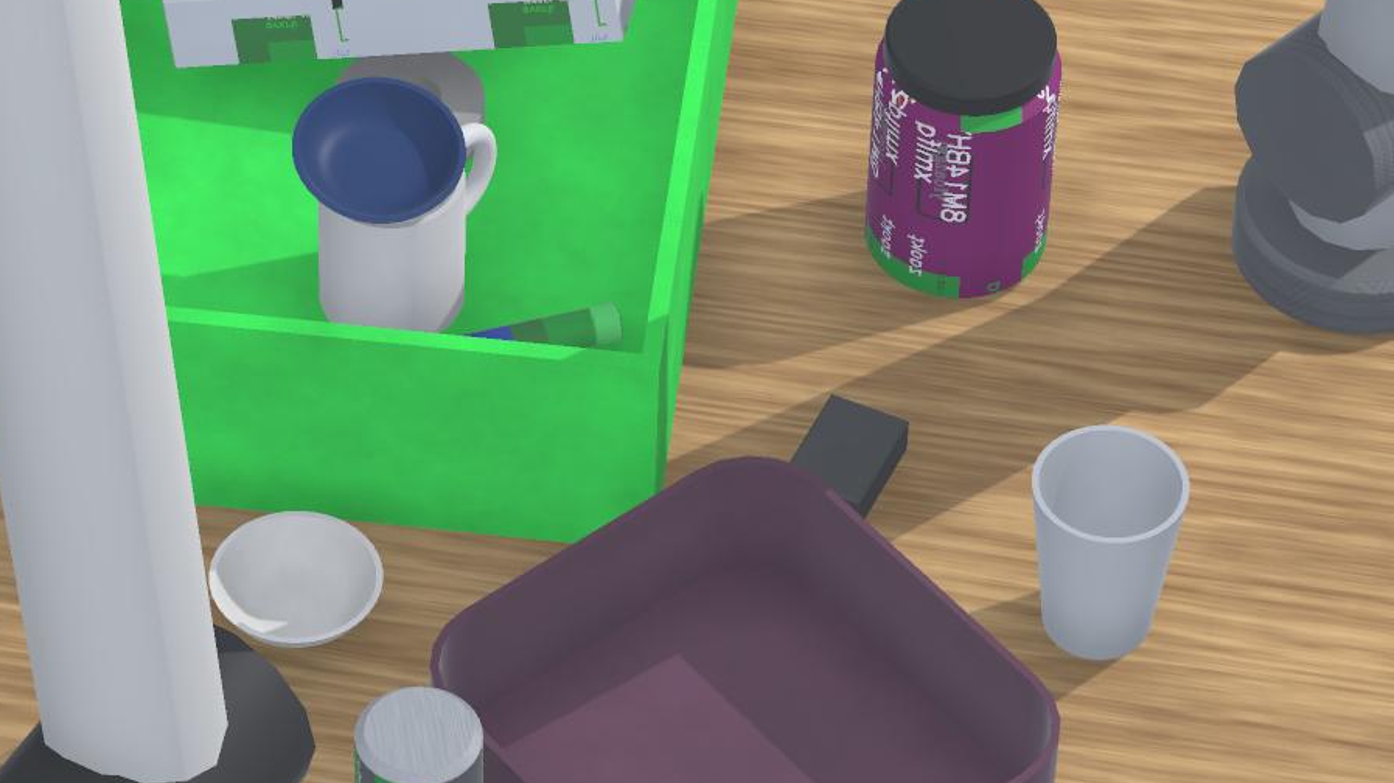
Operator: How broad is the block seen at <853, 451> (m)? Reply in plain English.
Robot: About 0.04 metres.
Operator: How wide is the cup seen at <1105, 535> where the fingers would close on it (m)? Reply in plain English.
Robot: About 0.06 metres.
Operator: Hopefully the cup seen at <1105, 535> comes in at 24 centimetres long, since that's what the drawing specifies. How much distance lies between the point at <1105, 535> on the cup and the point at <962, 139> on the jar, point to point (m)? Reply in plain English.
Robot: Around 0.19 metres.
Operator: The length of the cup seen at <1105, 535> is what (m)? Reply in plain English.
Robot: Around 0.1 metres, longest side.
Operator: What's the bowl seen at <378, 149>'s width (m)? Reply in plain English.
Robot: Roughly 0.08 metres.
